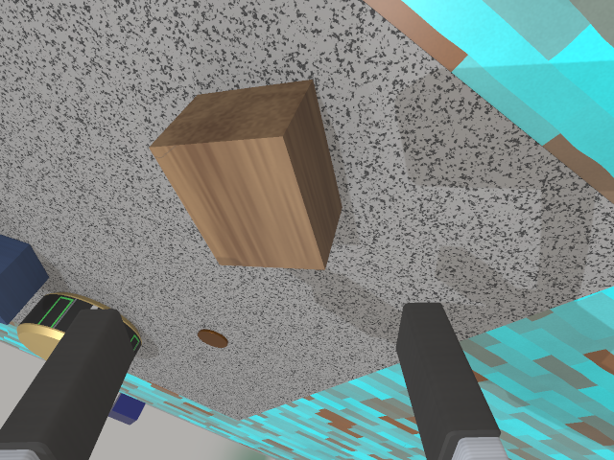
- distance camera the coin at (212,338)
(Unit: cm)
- 28 centimetres
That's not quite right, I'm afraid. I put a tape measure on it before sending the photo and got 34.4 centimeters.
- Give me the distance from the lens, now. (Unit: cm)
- 34.4 centimetres
